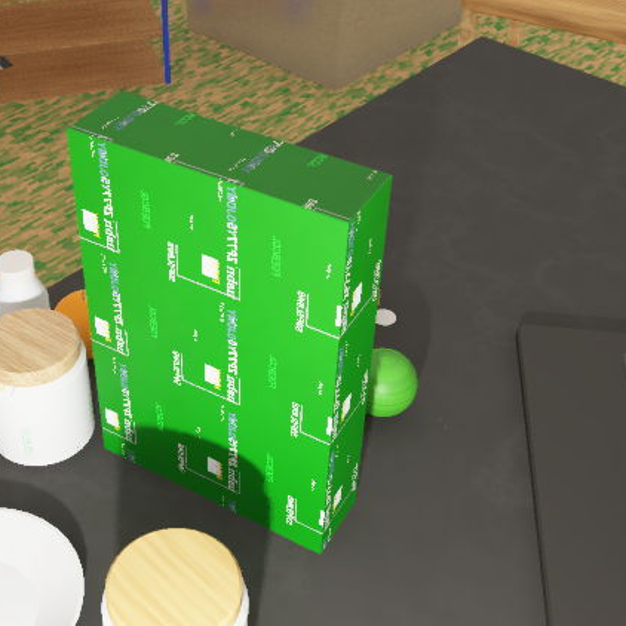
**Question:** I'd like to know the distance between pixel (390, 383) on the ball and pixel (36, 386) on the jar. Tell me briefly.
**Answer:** roughly 11 inches

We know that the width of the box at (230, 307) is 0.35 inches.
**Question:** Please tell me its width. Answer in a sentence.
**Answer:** About 8.1 inches, going by the photo. Is 0.35 inches a typo?

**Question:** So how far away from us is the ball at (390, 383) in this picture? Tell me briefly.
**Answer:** 32.1 inches, roughly.

